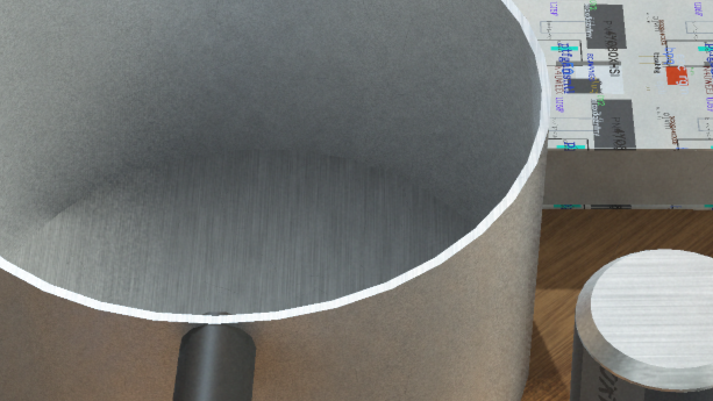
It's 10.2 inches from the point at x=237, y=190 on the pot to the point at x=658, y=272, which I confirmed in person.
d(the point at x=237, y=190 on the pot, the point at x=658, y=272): 10.2 inches.
